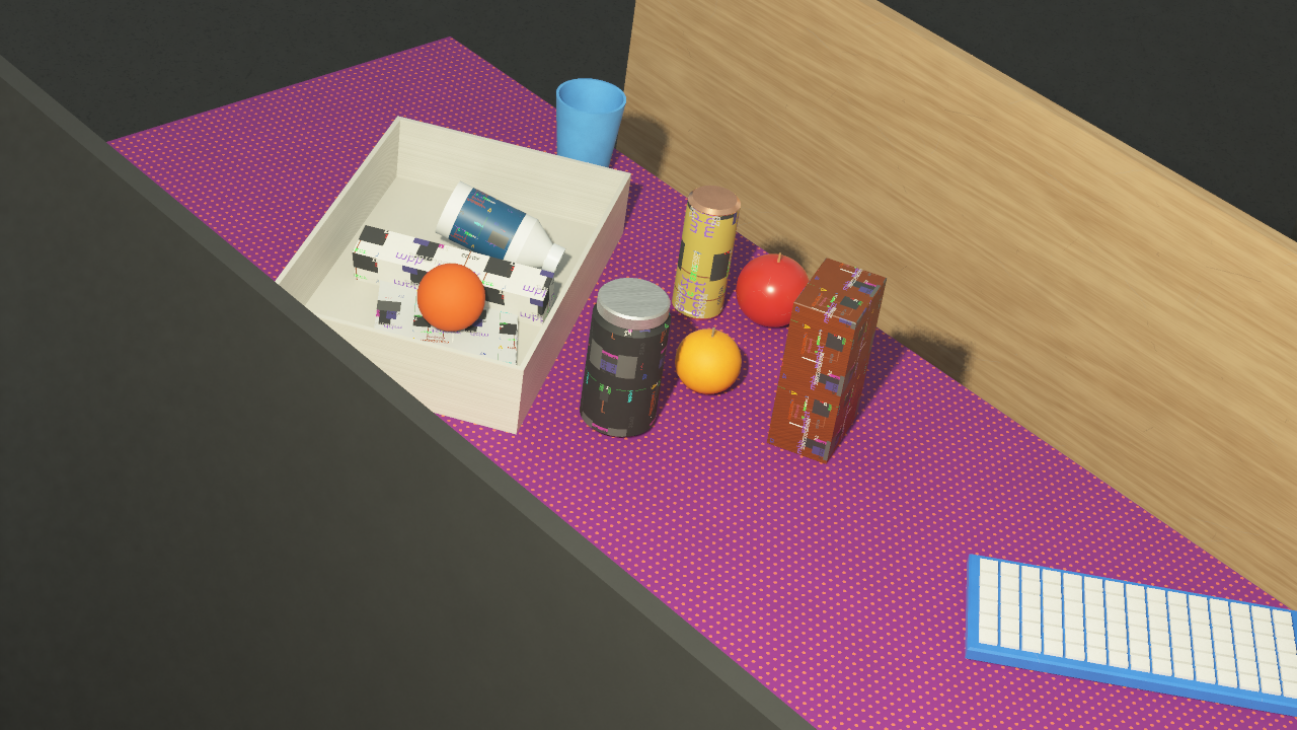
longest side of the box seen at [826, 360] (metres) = 0.19
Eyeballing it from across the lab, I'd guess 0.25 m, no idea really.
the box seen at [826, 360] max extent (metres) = 0.19
